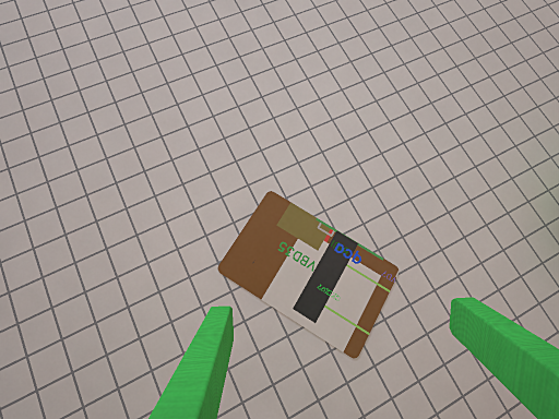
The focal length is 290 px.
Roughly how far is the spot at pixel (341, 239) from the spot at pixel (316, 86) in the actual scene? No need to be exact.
10 centimetres

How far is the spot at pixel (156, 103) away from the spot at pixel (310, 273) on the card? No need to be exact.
14 centimetres

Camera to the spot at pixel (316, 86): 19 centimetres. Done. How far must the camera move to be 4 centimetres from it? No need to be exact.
15 centimetres

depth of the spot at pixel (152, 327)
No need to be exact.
15 centimetres

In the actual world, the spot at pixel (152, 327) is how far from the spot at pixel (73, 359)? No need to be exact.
4 centimetres

